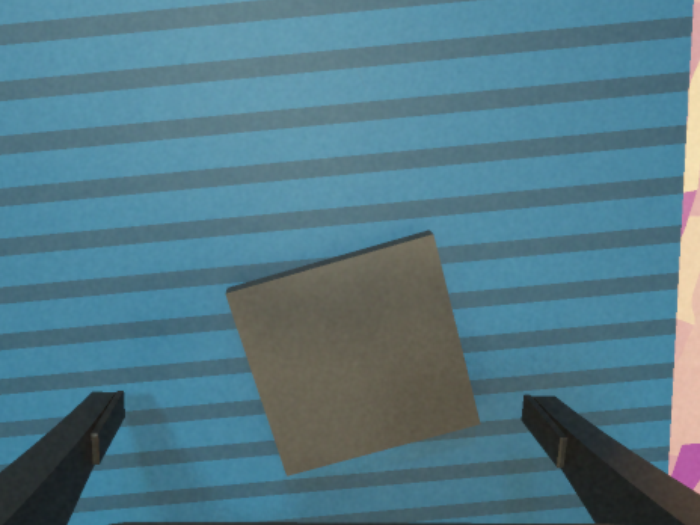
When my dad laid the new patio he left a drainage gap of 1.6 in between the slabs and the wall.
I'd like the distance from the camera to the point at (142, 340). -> 6.5 in
